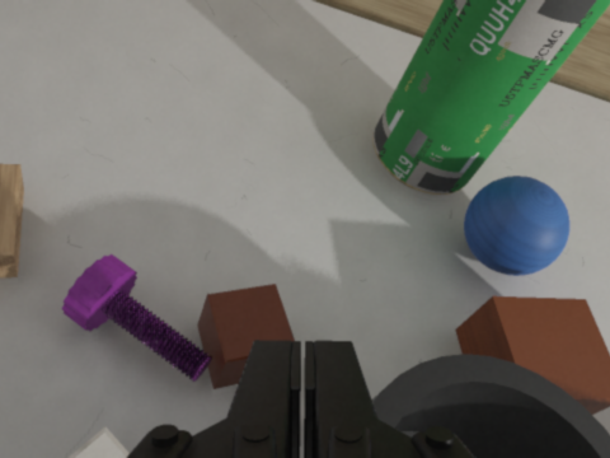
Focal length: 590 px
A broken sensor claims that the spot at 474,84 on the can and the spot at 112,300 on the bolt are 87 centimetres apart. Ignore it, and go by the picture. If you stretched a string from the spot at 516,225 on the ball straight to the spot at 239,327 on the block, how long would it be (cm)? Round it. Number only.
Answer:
12
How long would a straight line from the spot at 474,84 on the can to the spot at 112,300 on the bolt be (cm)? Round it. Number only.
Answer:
15
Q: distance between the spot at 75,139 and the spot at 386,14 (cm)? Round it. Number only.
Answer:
44
